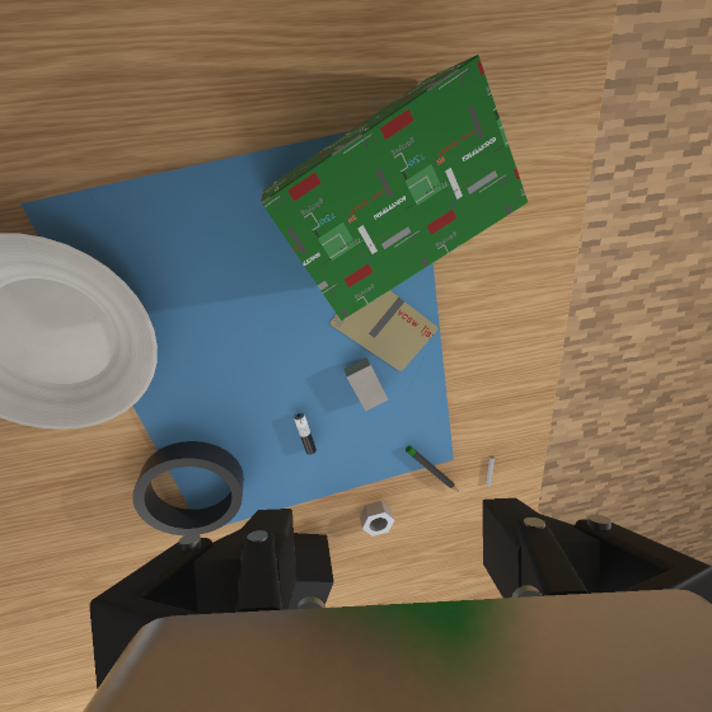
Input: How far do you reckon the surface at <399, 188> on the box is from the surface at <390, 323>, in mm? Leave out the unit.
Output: 144
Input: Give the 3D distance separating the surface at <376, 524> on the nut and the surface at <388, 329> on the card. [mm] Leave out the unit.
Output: 237
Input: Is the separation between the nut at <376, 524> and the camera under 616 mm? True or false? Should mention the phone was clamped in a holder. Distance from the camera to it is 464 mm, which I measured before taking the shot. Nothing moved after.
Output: true
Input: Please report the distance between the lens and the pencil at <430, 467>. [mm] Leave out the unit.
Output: 437
